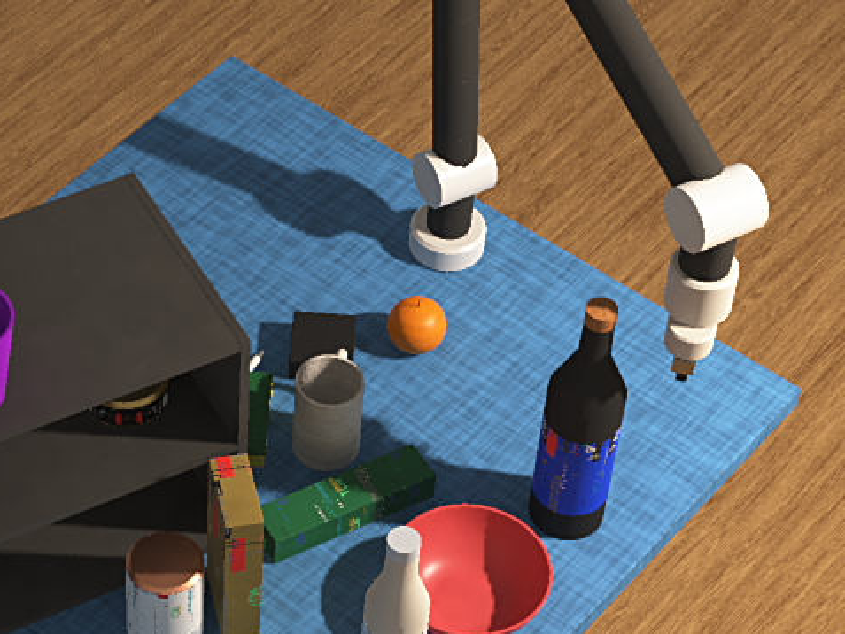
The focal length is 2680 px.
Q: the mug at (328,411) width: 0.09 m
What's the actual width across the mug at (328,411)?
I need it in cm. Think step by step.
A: Real span = 9.0 cm (your figure)
There's nothing to calculate: the width is 9.0 cm.
